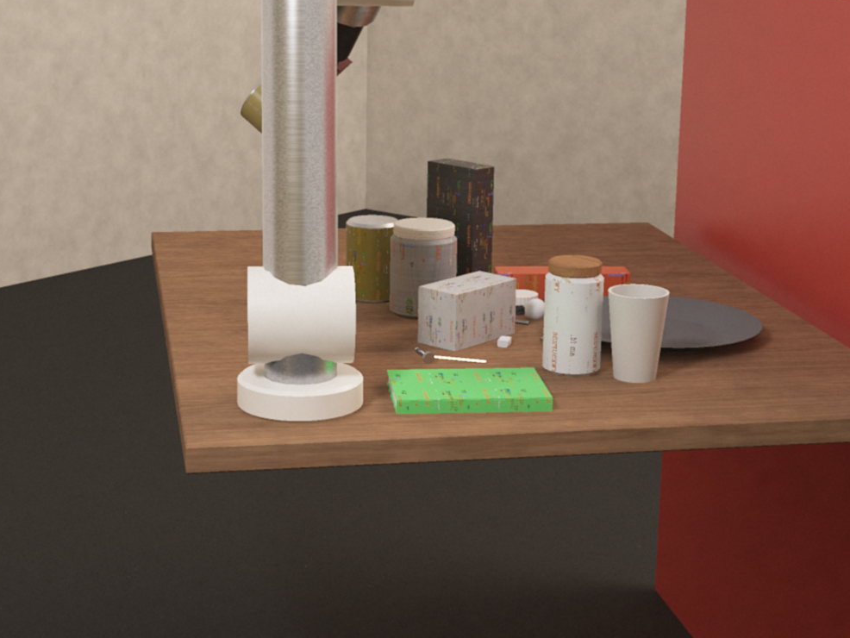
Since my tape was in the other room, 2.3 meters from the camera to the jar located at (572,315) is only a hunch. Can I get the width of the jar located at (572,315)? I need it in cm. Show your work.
Distance ≈ 196.6 cm
Edge pixels: (544, 315), (601, 317)
Span in pixels = √((601 − 544)² + (317 − 315)²) = 57 px
Focal length ≈ 1690 px
True span = distance × span in pixels / focal length = 196.6 × 57 / 1690 = 6.6 cm
